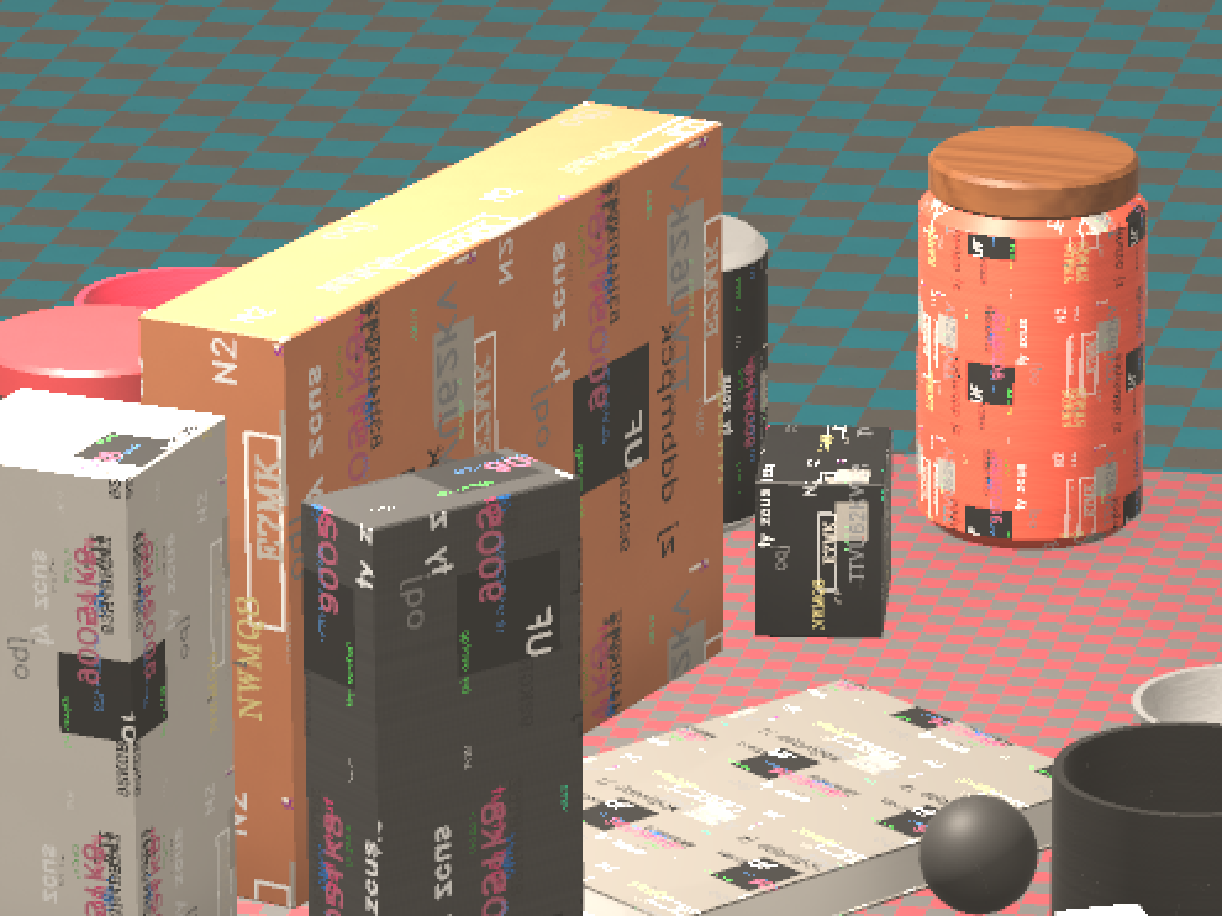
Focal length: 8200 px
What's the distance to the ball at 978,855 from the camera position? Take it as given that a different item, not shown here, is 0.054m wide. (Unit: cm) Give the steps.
True size ~ 3.8 cm
Opposite edges: (937, 812), (1019, 894)
Apparent size = sqrt((1019 - 937)**2 + (894 - 812)**2) = 116 px
Distance from the camera = focal length * true size / apparent size = 8200 * 3.8 / 116 = 268.6 cm
